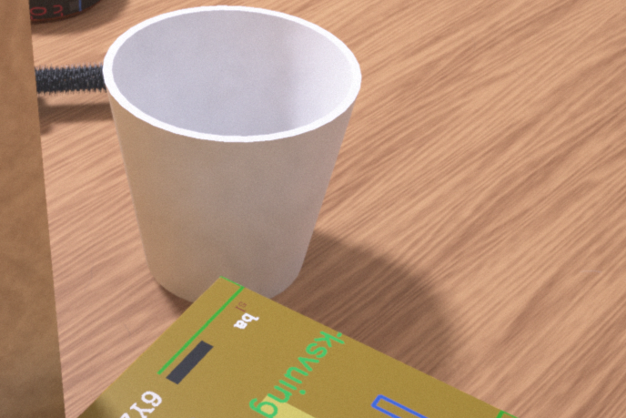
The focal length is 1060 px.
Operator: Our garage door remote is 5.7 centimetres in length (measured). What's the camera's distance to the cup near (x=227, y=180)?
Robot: 34.9 centimetres.
